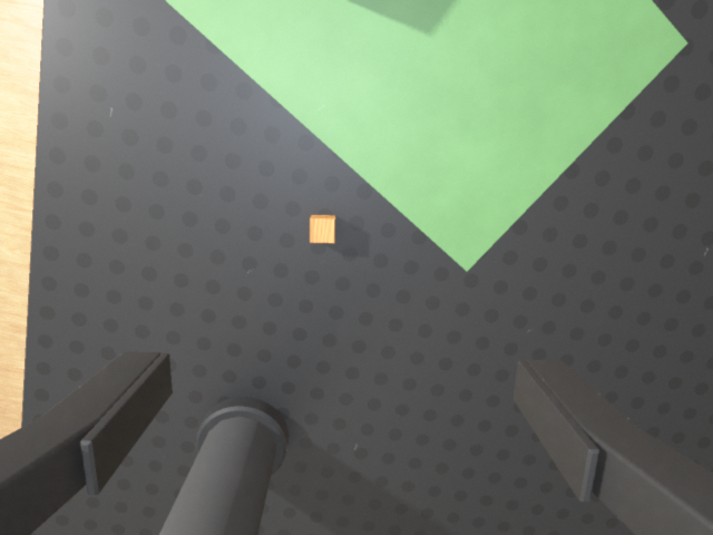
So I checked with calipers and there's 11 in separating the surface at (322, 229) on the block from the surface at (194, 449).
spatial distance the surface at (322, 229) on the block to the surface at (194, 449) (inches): 11
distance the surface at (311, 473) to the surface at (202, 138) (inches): 14.2
